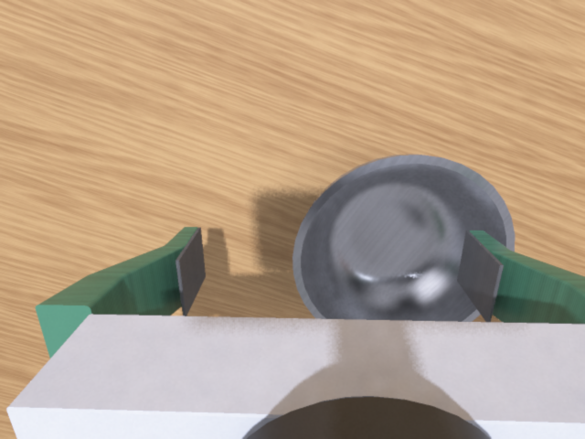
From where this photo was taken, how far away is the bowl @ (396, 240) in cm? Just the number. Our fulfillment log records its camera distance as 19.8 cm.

19.8

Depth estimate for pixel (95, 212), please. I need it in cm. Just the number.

19.9

